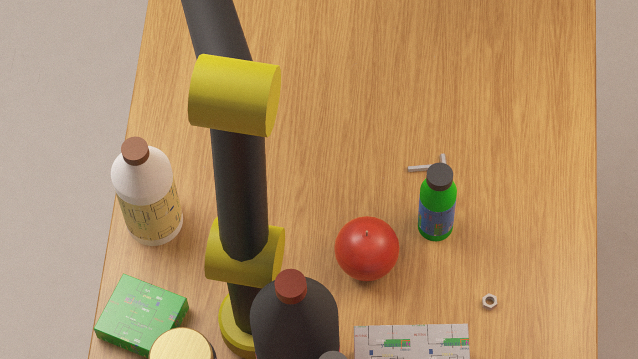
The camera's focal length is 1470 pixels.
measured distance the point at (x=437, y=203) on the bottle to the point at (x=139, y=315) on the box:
0.4m.
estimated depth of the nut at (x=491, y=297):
1.7m.
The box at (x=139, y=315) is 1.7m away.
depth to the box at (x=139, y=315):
1.7m.
